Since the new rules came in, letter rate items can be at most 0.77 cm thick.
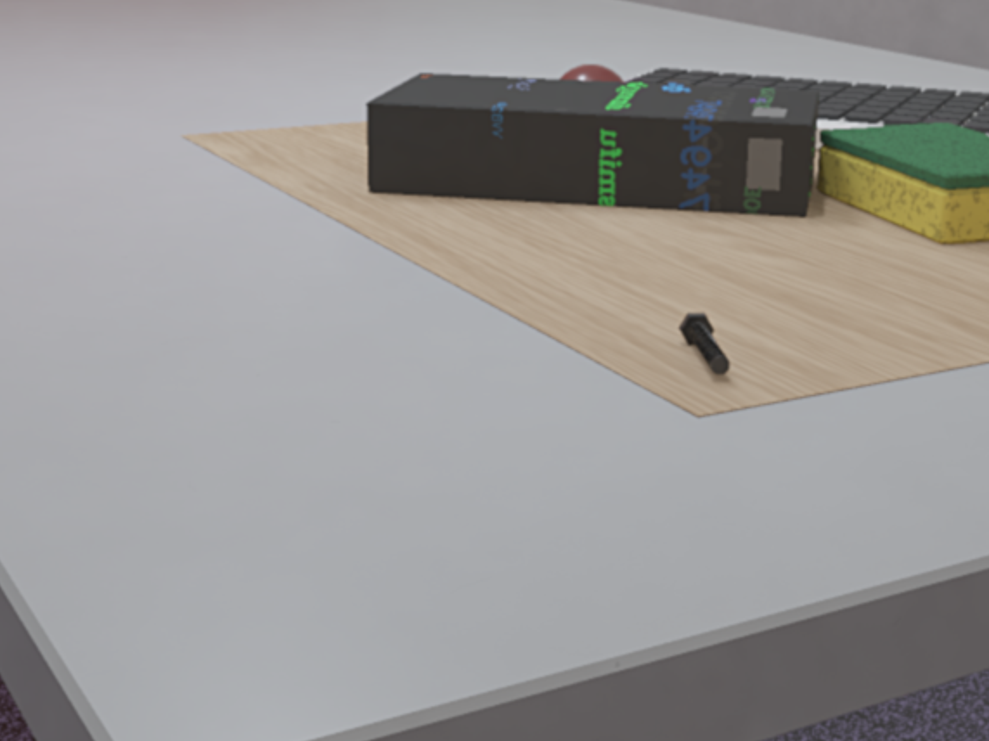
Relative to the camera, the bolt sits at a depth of 49.2 cm.
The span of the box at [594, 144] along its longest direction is 18.4 cm.
